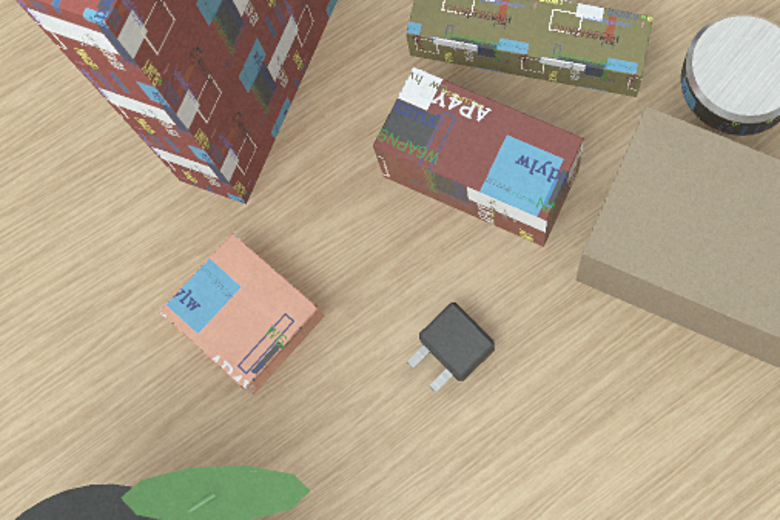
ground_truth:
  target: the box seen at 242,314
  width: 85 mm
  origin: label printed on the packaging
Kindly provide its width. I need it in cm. 8.5
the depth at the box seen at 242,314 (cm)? 76.9
